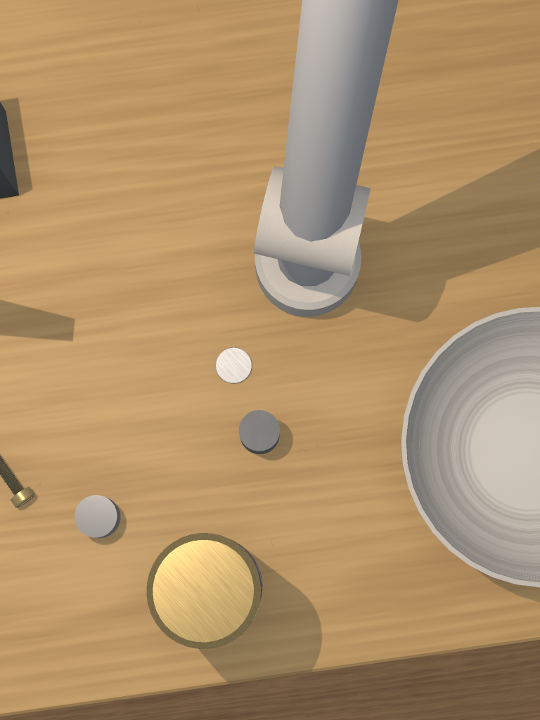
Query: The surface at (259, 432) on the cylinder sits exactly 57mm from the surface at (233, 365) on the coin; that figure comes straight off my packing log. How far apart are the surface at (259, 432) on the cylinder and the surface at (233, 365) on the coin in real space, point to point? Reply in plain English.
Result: Based on your figure, 57mm.
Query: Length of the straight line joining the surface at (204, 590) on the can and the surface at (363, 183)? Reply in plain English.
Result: 315mm
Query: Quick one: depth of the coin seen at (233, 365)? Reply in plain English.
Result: The camera is 937mm from the coin seen at (233, 365).
